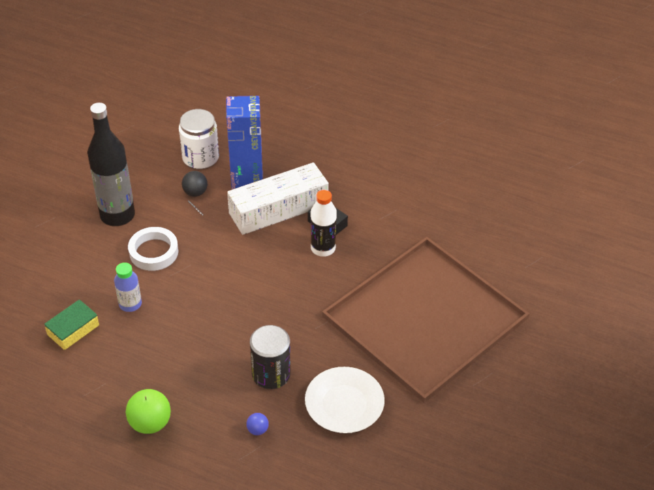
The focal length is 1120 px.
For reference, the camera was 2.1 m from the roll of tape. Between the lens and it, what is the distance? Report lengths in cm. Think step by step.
Distance = 210.0 cm (your figure)
Answer: 210.0 cm
